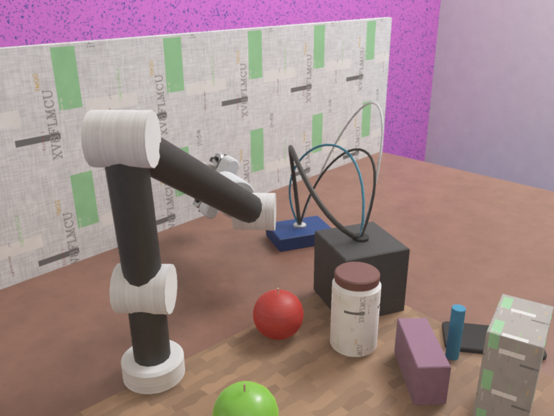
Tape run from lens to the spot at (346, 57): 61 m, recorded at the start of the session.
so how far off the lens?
About 61 inches, going by the photo. Is 61 m a typo?
